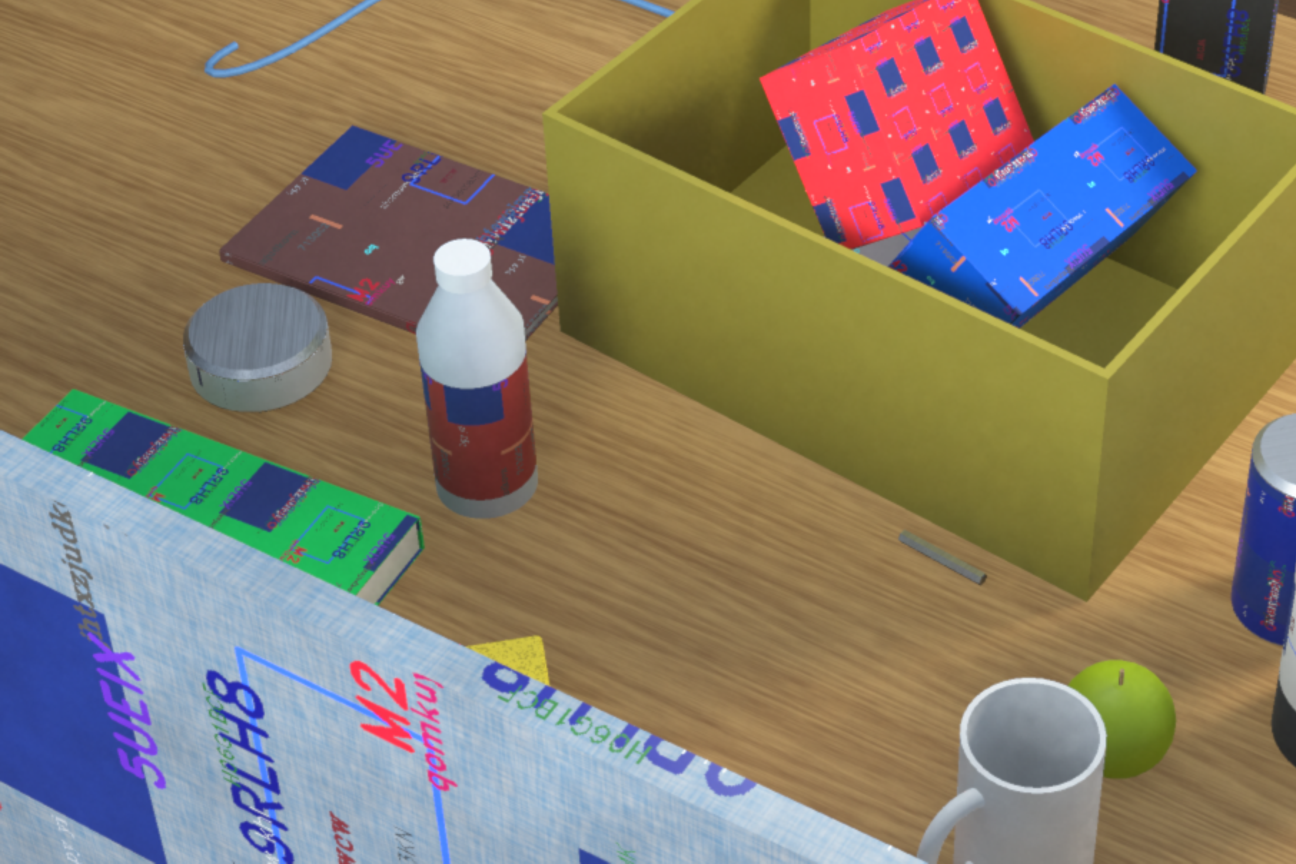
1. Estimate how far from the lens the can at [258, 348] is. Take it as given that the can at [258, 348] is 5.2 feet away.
It's 5.2 feet away.
